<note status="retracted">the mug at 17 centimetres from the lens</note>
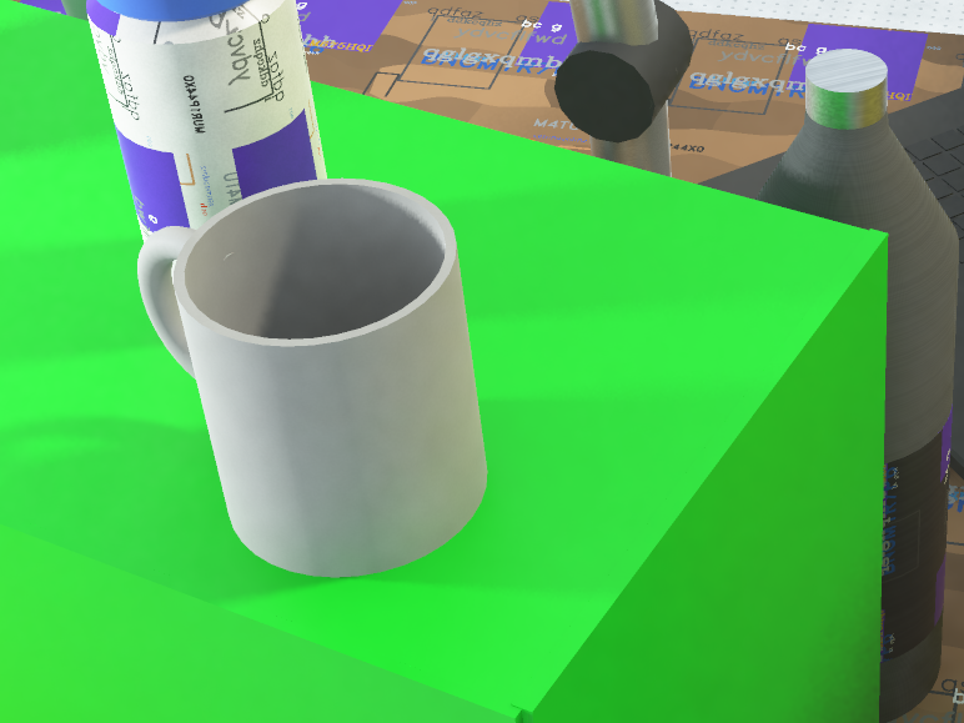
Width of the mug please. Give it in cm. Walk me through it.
Depth ≈ 60.1 cm
Edges: (207, 424), (468, 328)
Span in pixels = sqrt((468 - 207)^2 + (424 - 328)^2) = 278 px
Focal length ≈ 2150 px
Actual span = depth * span in pixels / focal length = 60.1 * 278 / 2150 = 7.8 cm
